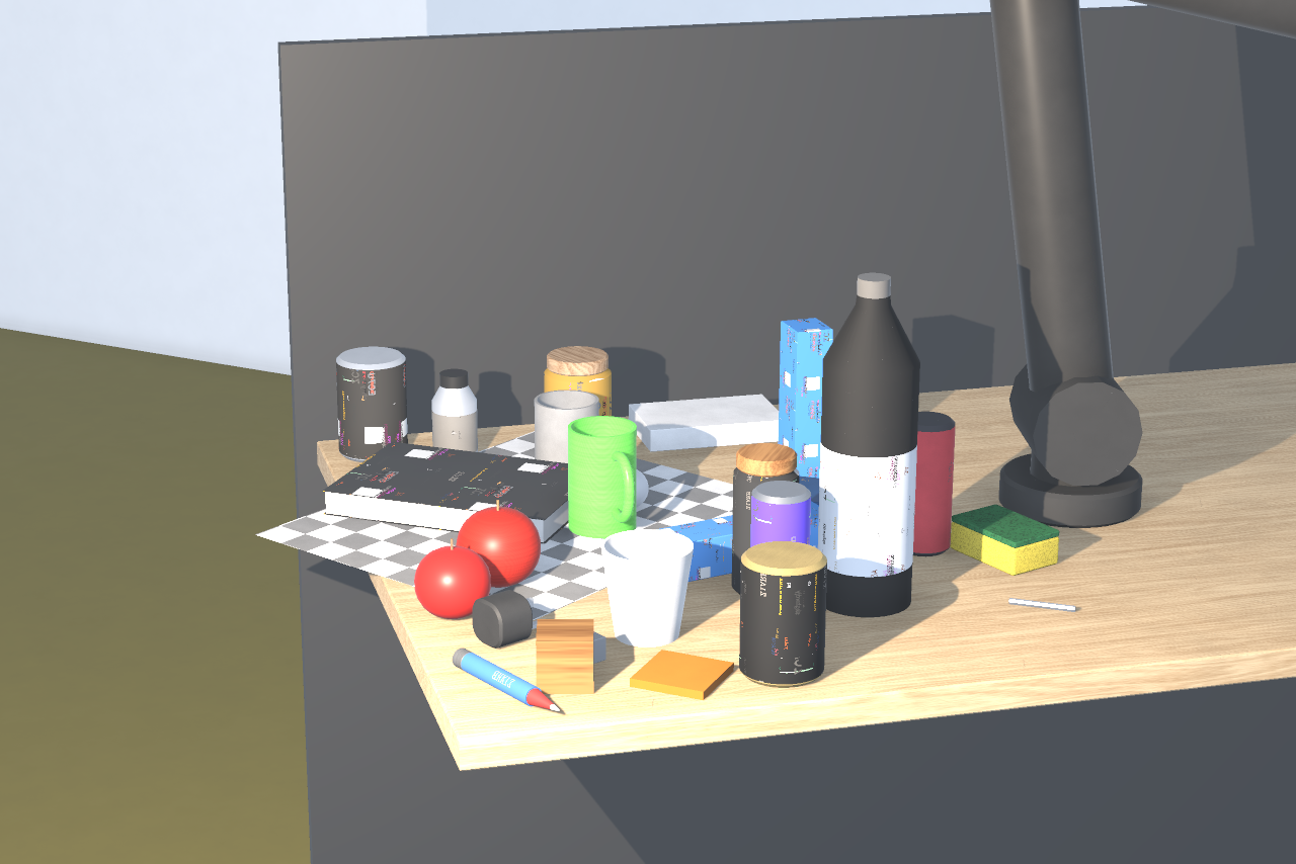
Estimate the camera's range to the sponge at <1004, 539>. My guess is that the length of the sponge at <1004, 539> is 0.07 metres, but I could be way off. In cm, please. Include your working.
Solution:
Actual span ~ 10.9 cm
Edge pixels: (952, 518), (1057, 561)
Span in pixels = sqrt((1057 - 952)**2 + (561 - 518)**2) = 113 px
Focal length ~ 2650 px
Depth = focal length * actual span / span in pixels = 2650 * 10.9 / 113 = 255.6 cm
